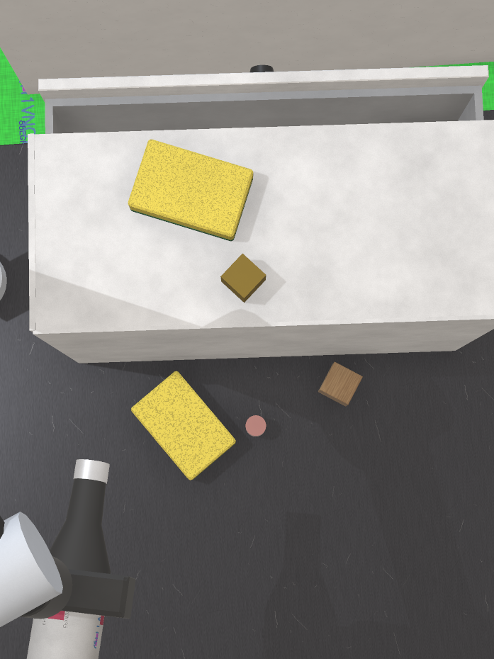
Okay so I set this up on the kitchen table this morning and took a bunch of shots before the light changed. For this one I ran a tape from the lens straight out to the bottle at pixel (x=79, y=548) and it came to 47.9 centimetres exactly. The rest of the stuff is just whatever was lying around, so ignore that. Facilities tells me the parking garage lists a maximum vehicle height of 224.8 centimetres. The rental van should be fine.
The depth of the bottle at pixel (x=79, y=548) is 47.9 centimetres.
